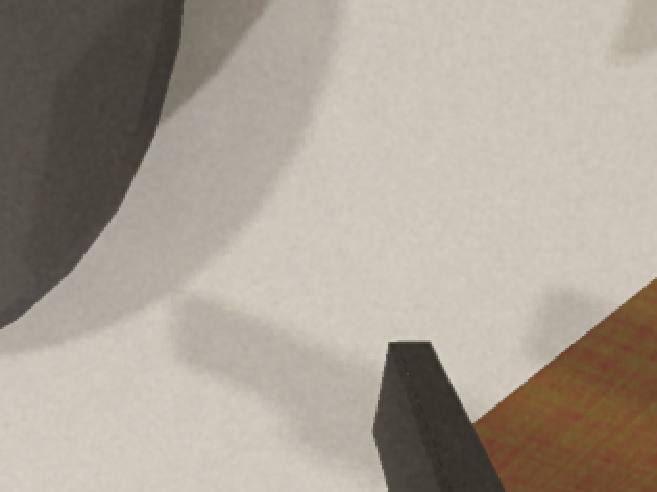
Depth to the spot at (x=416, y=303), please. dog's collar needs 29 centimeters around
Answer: 16 centimeters
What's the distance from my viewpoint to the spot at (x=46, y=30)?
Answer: 10 centimeters
